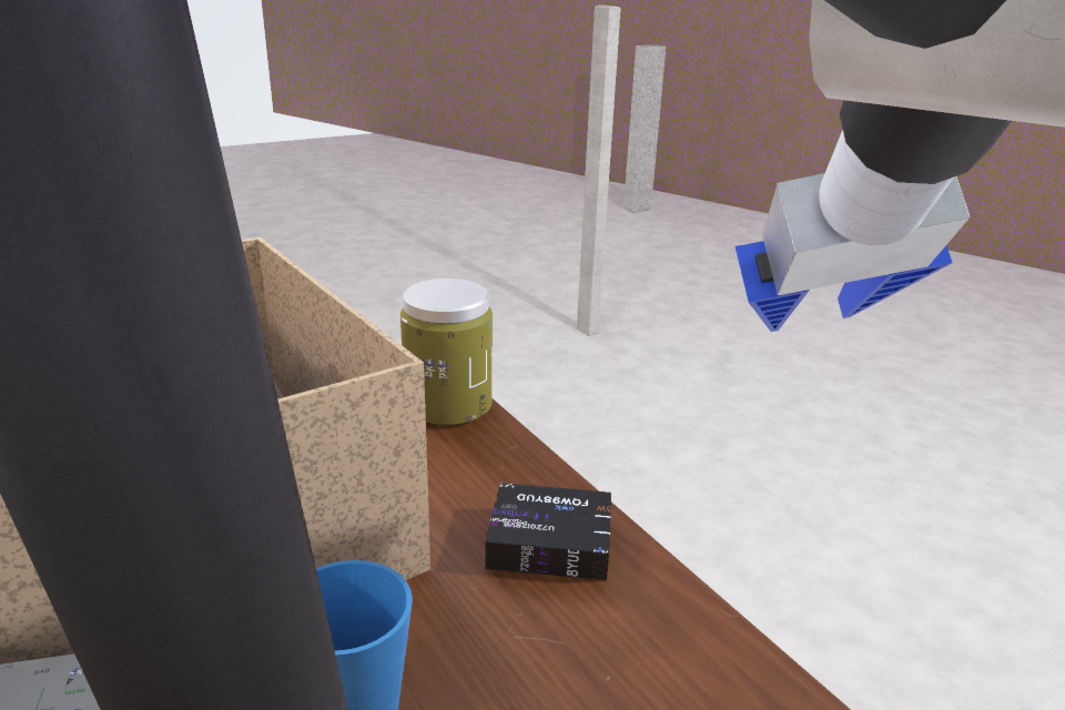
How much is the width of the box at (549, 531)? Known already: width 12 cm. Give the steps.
Physical size = 12.0 cm, as given
So the width is 12.0 cm.
